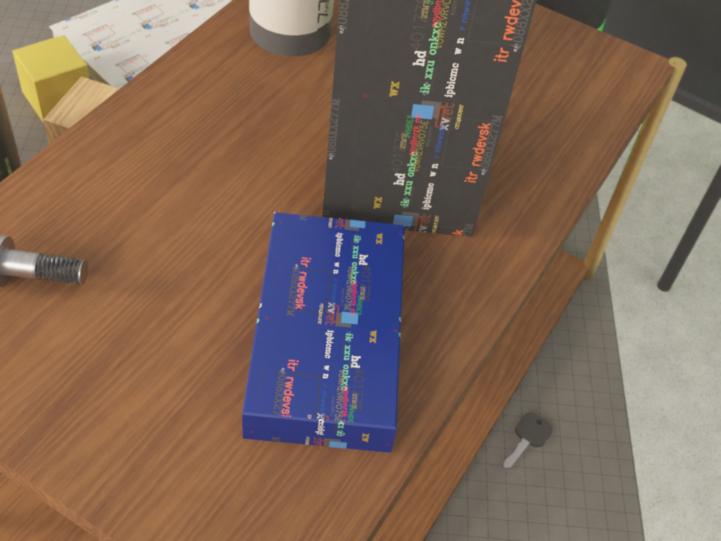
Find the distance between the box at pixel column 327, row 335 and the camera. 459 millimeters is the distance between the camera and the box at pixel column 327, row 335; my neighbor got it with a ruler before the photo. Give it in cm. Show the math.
Distance from the camera = 45.9 cm (from the question)
So the depth is 45.9 cm.
